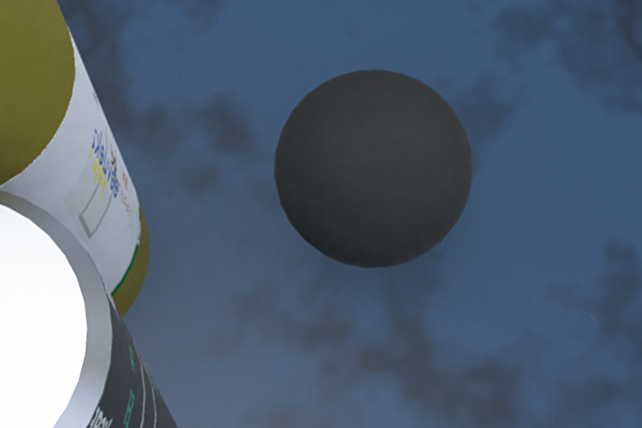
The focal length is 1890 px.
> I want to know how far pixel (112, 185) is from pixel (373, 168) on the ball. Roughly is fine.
About 6 cm.
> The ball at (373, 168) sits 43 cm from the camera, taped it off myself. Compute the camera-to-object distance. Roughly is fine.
43 cm.
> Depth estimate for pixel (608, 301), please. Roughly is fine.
About 46 cm.
